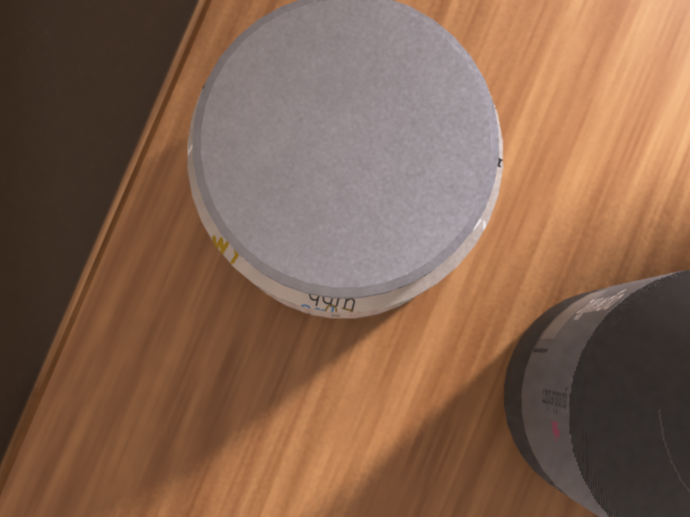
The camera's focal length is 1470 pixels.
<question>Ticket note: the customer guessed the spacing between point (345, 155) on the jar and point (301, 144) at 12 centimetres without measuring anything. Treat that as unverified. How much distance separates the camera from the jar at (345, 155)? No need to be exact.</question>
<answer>32 centimetres</answer>
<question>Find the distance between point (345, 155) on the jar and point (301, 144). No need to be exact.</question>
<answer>1 centimetre</answer>
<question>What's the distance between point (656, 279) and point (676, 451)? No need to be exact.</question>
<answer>6 centimetres</answer>
